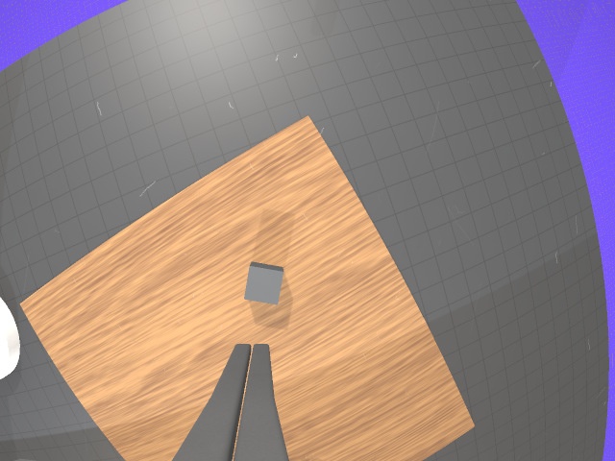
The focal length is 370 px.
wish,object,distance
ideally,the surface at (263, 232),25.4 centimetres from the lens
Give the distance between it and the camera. approx. 26.1 centimetres
